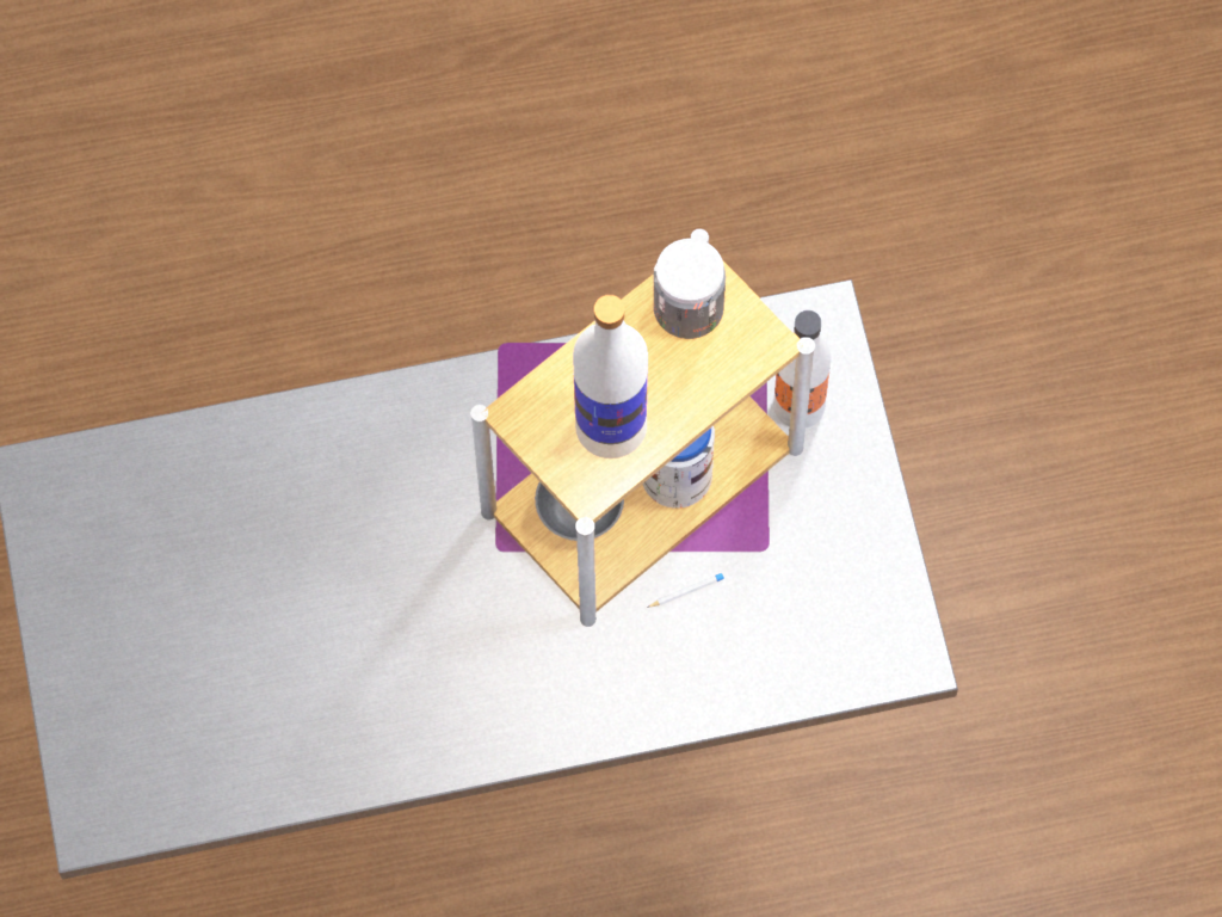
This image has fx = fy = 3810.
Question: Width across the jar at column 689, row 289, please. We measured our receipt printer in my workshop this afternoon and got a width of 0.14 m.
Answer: 0.07 m.

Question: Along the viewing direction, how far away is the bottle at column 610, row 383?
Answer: 3.86 m.

